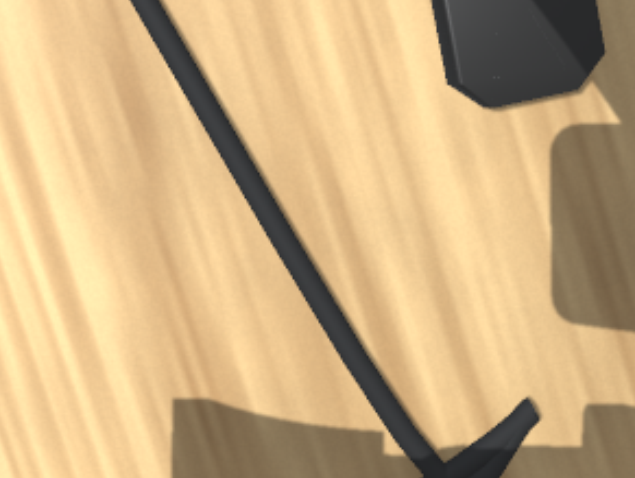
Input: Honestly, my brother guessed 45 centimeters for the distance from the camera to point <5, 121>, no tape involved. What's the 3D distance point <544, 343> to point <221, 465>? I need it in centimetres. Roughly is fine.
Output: 7 centimeters.
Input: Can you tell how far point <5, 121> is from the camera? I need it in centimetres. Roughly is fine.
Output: 22 centimeters.
